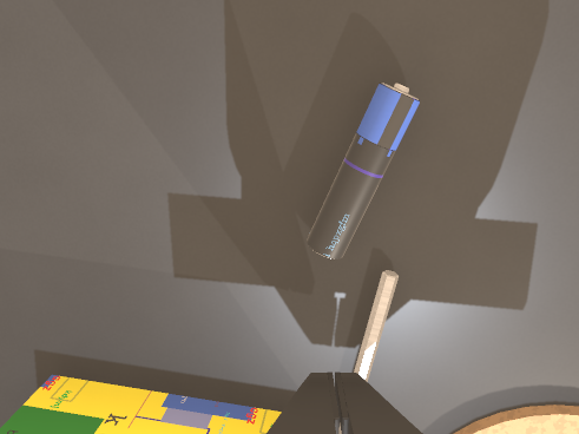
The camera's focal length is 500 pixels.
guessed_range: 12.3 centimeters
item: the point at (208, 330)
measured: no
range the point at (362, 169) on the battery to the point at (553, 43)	5.2 centimeters
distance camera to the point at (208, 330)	14.9 centimeters
